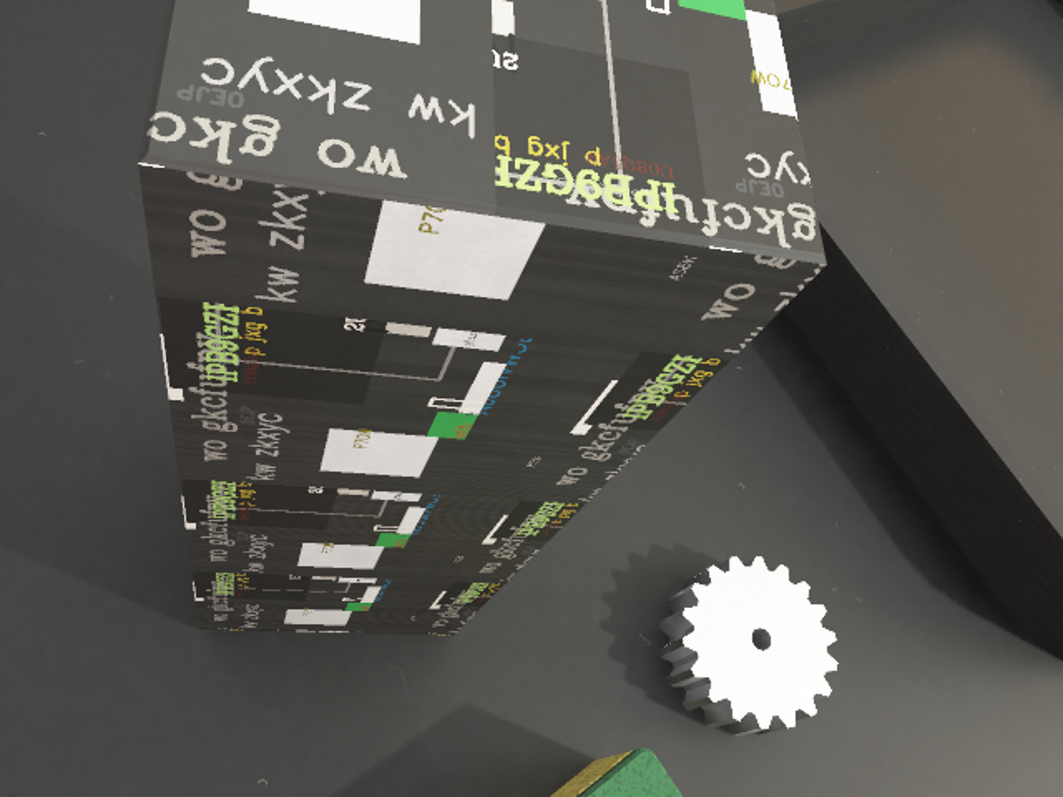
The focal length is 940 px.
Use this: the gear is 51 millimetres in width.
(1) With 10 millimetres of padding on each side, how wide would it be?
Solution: 71 millimetres
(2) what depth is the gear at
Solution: 280 millimetres
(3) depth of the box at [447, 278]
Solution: 103 millimetres
